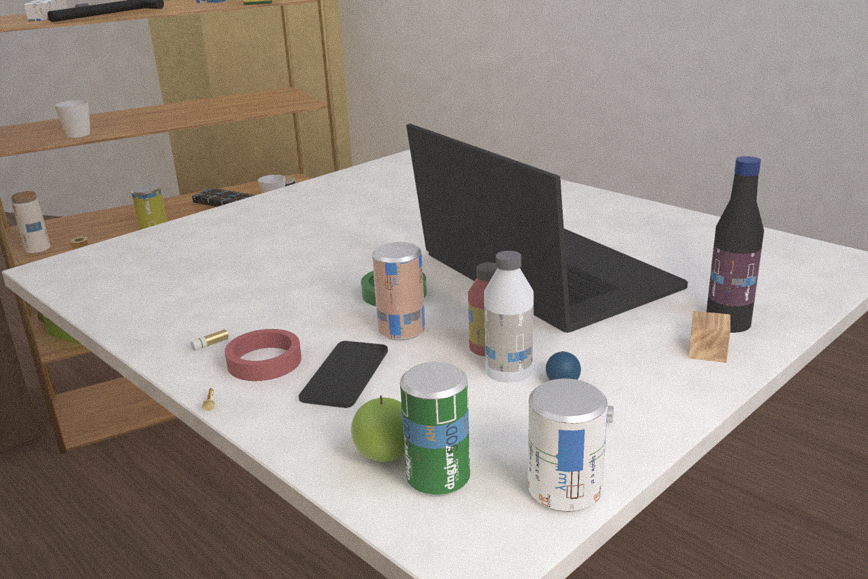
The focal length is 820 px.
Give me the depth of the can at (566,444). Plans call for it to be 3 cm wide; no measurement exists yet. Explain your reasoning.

Physical span ≈ 7.2 cm
Opposite edges: (528, 445), (605, 445)
Span in pixels = 605 − 528 = 77 px
Distance from the camera = focal length × physical span / span in pixels = 820 × 7.2 / 77 = 76.7 cm
